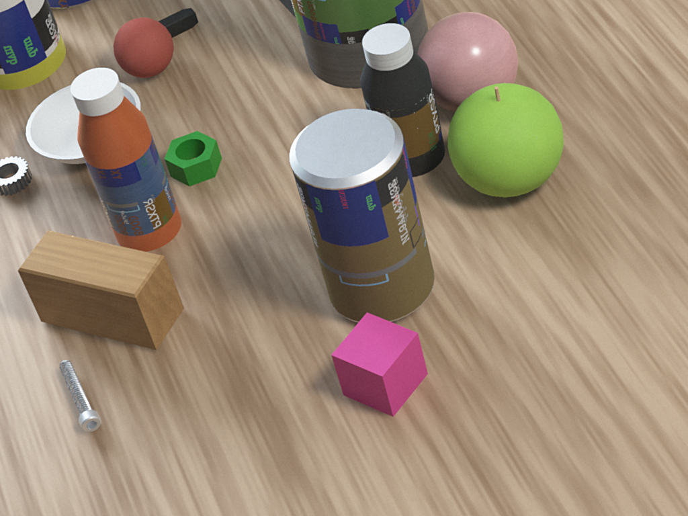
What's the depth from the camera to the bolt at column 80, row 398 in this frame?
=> 43.3 inches
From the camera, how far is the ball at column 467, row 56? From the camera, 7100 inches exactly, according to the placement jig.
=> Roughly 46.3 inches. The 7100 inches figure must have the wrong number or unit.
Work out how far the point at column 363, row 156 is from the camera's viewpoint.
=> 40.6 inches
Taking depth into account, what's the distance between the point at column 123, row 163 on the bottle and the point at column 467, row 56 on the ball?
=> 9.1 inches
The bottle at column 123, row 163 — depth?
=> 44.8 inches
